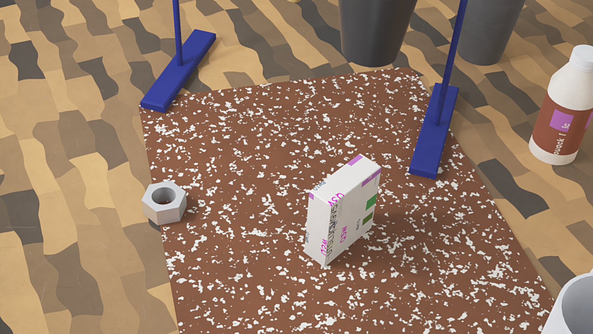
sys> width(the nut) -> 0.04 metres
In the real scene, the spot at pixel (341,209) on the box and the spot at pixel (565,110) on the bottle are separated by 0.26 metres, point to point.
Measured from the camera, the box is 0.65 metres away.
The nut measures 0.04 metres across.
